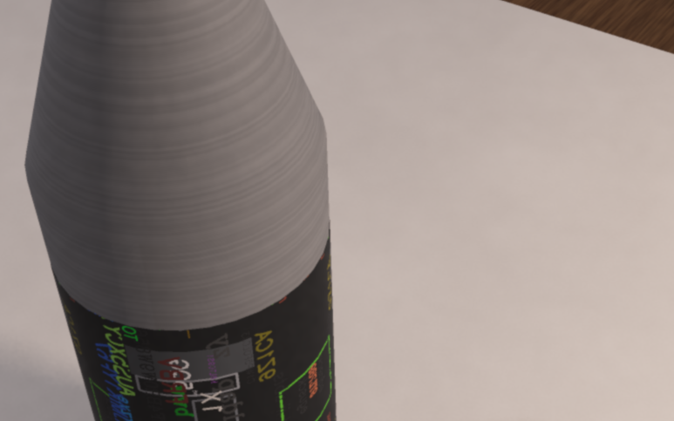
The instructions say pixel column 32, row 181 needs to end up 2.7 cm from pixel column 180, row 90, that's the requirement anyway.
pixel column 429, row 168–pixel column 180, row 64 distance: 25.4 cm
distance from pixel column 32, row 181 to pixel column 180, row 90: 4 cm
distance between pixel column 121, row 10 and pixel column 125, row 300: 5.6 cm
